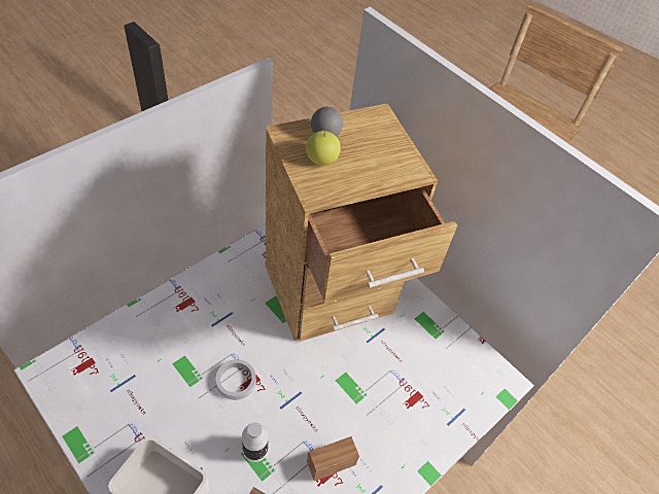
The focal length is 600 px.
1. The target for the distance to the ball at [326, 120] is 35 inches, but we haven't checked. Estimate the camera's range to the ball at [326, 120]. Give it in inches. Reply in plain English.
The depth at the ball at [326, 120] is 47.3 inches.
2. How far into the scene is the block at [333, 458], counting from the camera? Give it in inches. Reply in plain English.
The camera sees the block at [333, 458] at a depth of 50.9 inches.
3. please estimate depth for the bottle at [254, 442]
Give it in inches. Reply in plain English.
The distance between the lens and the bottle at [254, 442] is 49.7 inches.
